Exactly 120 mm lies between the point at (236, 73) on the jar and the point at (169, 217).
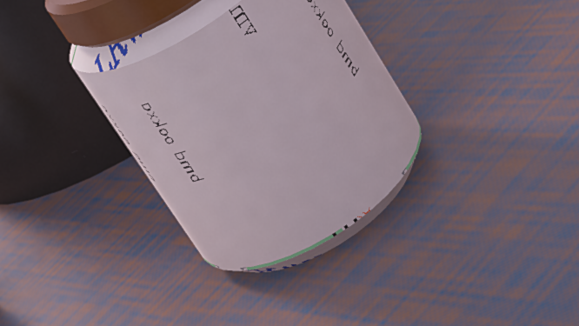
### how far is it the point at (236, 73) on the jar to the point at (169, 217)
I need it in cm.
12

